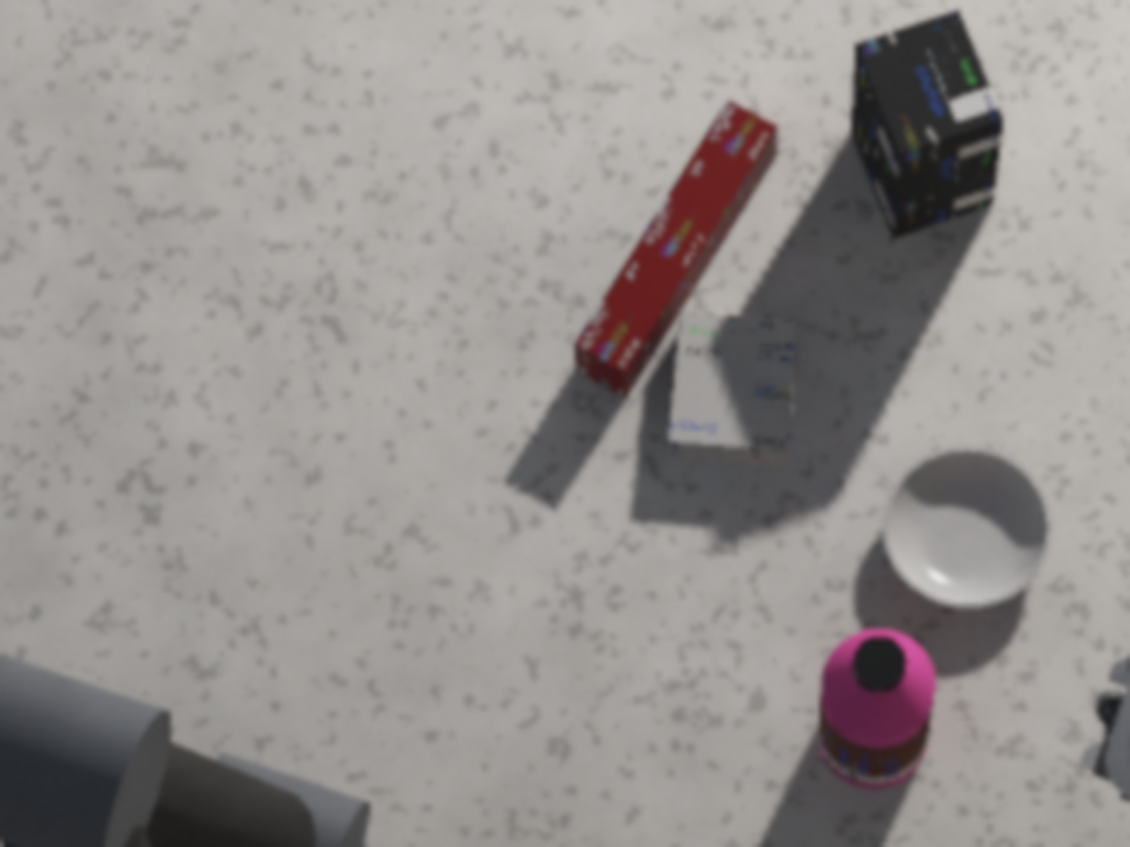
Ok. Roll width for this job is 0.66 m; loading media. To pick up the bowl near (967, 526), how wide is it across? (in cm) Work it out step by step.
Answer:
Depth ≈ 263.8 cm
Edge pixels: (909, 469), (1023, 582)
Span in the image = √((1023 − 909)² + (582 − 469)²) = 161 px
Focal length ≈ 4520 px
Physical span = depth × span in the image / focal length = 263.8 × 161 / 4520 = 9.4 cm
